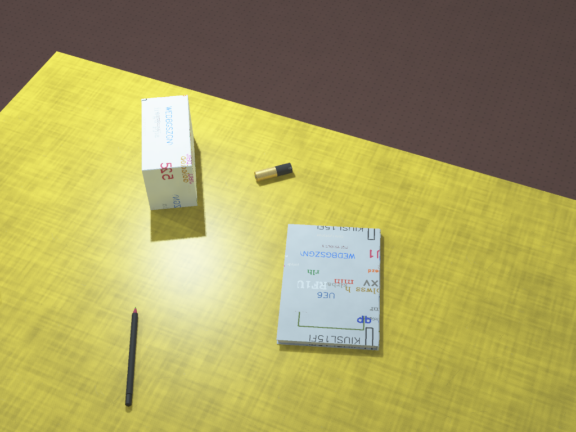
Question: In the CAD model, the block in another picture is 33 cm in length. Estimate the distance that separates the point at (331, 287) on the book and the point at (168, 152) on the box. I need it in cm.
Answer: 26.6 cm.

